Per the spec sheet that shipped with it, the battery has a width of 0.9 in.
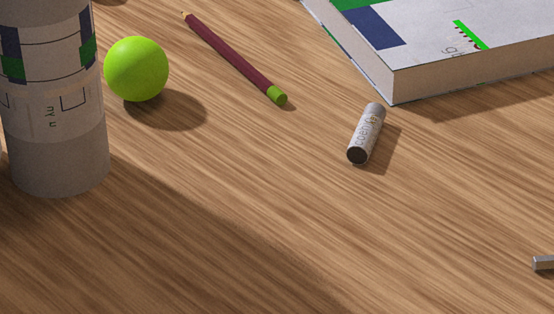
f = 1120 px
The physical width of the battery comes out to 0.9 in.
